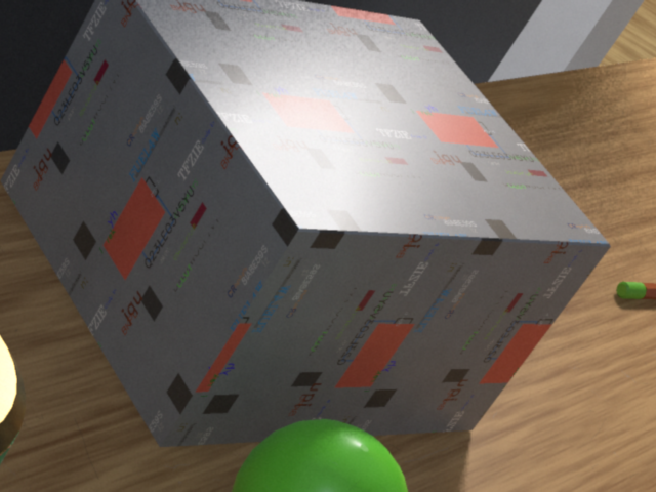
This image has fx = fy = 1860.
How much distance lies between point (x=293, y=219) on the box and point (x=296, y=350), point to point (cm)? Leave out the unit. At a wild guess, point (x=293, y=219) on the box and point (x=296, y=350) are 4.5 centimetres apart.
6.1
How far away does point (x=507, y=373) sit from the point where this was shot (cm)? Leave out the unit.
70.2
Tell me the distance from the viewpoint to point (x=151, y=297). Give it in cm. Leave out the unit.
62
